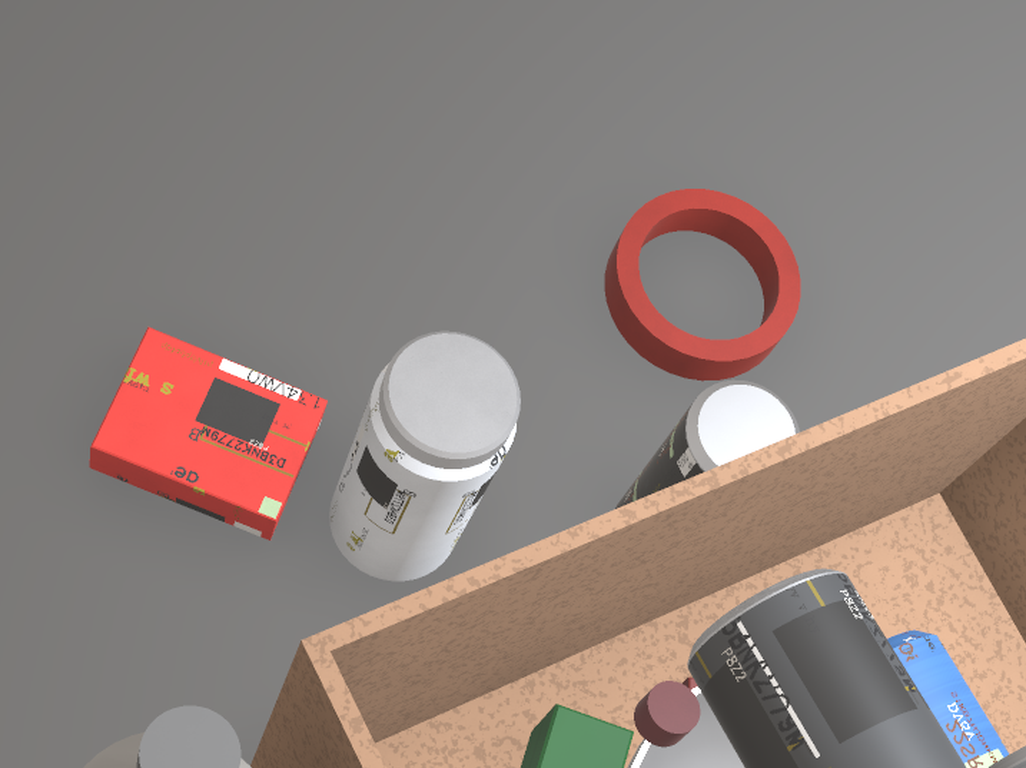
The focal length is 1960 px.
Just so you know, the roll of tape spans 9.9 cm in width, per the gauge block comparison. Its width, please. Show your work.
Physical size ≈ 9.9 cm (given)
So the width is 9.9 cm.
